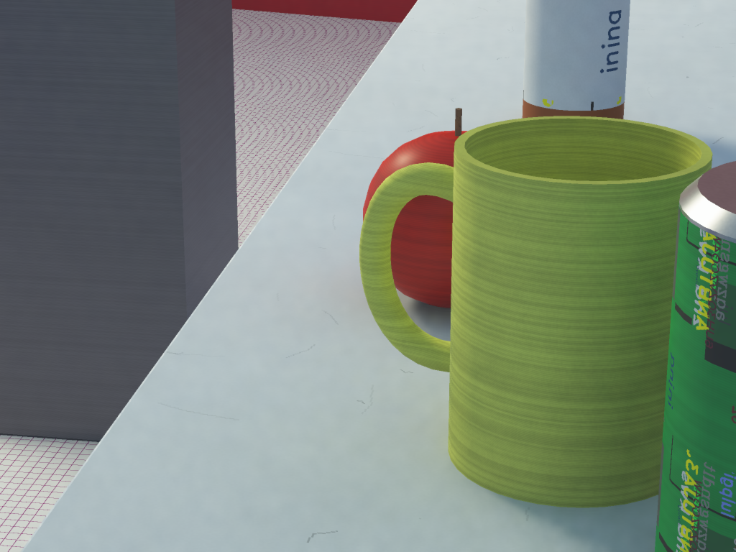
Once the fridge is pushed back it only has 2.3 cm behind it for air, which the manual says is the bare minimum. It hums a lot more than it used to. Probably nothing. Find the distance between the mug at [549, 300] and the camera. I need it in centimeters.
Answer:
45 cm.
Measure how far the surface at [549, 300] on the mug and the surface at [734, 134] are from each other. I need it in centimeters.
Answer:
44.4 cm.
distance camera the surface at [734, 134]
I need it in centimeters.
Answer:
86.3 cm.
